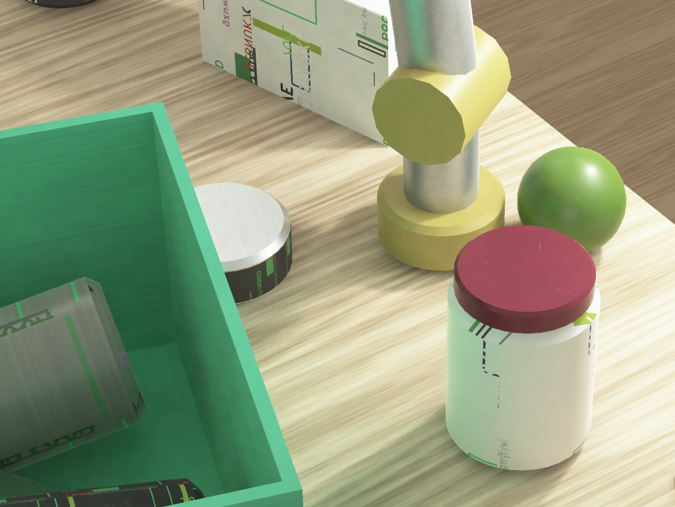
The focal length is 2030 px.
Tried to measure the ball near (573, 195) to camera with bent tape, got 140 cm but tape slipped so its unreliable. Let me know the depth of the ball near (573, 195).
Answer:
Approx. 120.7 cm.
